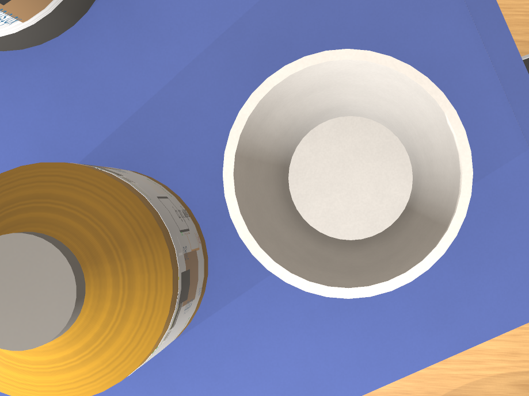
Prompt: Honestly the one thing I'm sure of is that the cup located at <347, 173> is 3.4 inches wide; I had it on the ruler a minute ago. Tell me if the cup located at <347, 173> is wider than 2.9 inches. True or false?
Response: True.

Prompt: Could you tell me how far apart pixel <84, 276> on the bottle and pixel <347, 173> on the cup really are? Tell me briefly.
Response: Straight line: 7.1 inches.

